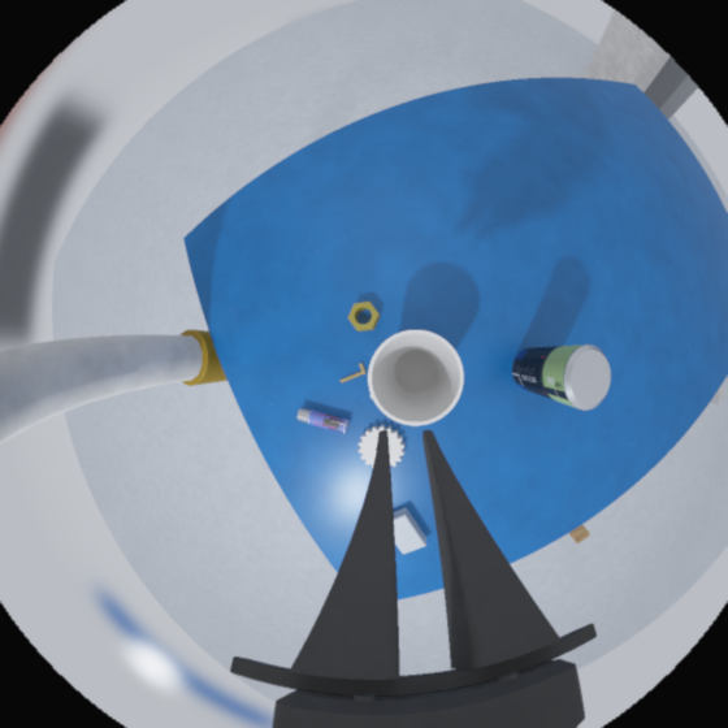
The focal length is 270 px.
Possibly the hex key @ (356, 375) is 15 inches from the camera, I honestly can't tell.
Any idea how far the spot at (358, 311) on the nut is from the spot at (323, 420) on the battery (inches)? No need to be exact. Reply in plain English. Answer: Going straight from the spot at (358, 311) on the nut to the spot at (323, 420) on the battery covers 6 inches.
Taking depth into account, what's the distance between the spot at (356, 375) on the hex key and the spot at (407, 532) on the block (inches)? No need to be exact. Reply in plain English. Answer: Between the spot at (356, 375) on the hex key and the spot at (407, 532) on the block, the distance is 9 inches.
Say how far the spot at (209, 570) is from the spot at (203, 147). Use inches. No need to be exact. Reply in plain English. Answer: From the spot at (209, 570) to the spot at (203, 147) it is 143 inches.
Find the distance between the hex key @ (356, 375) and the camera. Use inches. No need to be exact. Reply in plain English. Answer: The depth of the hex key @ (356, 375) is 13 inches.
